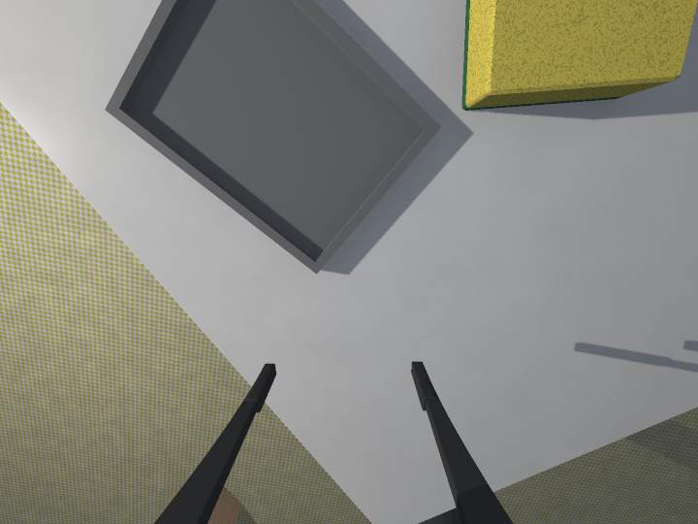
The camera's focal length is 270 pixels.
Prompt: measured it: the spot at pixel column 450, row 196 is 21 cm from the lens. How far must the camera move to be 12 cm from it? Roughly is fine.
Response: 9 cm

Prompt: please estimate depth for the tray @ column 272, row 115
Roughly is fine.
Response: About 19 cm

